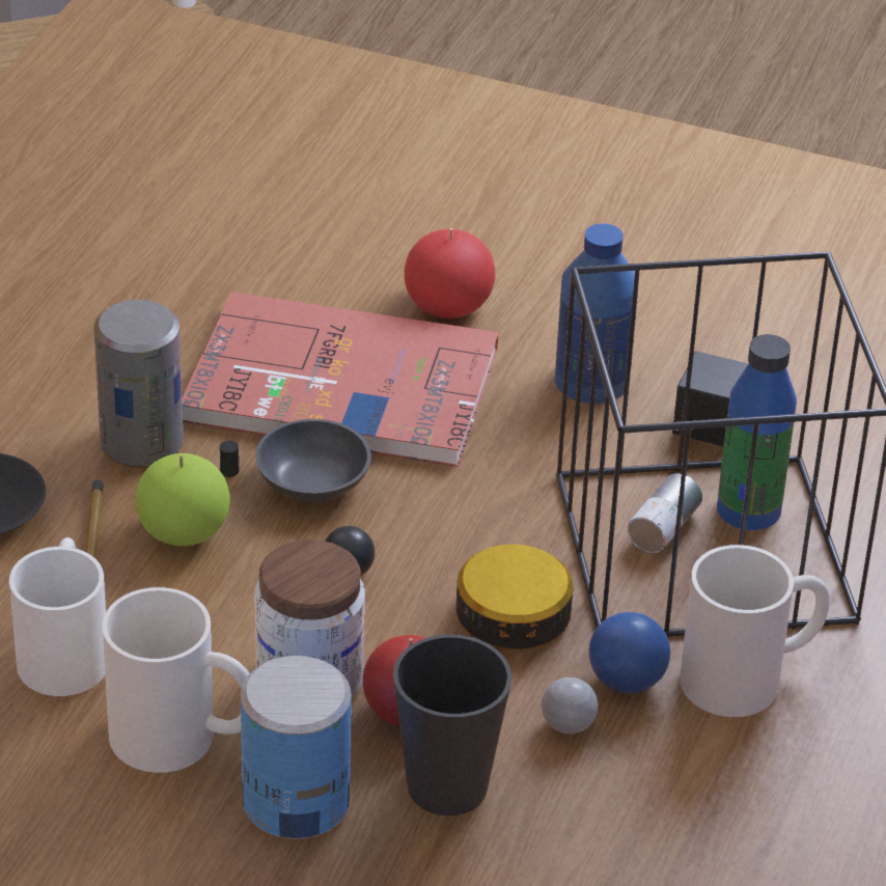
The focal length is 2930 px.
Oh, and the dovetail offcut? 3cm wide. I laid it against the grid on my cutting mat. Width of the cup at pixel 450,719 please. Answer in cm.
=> 7cm
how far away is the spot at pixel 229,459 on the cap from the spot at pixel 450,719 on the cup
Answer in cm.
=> 41cm
